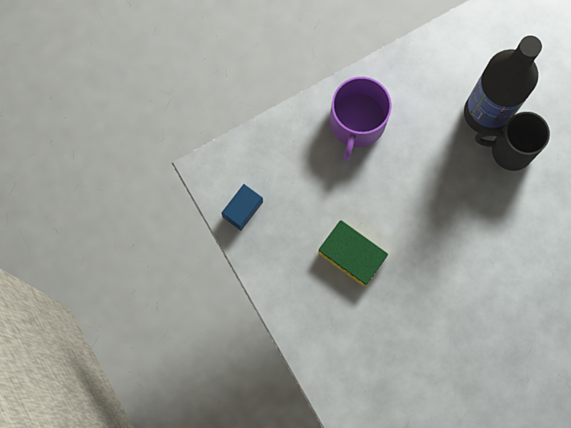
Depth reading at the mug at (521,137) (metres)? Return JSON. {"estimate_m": 1.69}
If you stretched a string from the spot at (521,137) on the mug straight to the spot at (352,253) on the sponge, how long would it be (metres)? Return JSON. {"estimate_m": 0.34}
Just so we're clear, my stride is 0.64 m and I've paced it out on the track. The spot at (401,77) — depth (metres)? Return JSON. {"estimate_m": 1.71}
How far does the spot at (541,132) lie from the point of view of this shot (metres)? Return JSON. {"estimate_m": 1.62}
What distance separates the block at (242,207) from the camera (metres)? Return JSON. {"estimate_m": 1.63}
